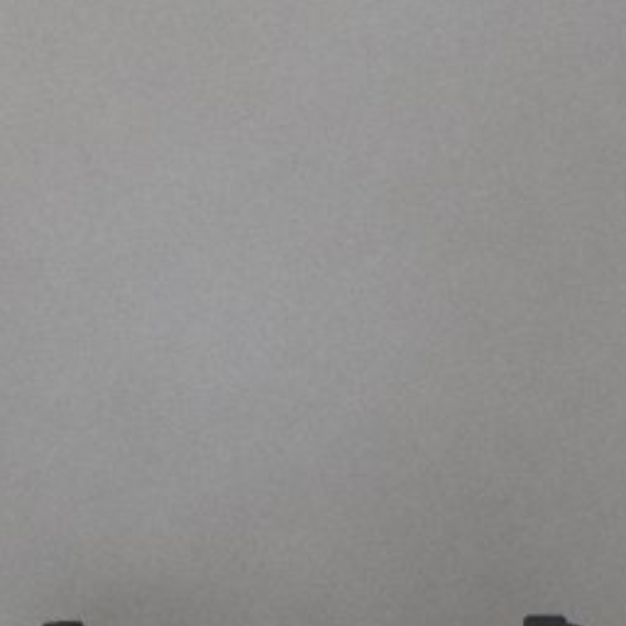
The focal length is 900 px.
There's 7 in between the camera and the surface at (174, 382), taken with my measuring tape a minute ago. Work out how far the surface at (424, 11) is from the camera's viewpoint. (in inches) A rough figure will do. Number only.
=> 7
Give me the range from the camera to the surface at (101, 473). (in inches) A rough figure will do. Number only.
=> 7
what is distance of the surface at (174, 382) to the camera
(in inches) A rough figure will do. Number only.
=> 7
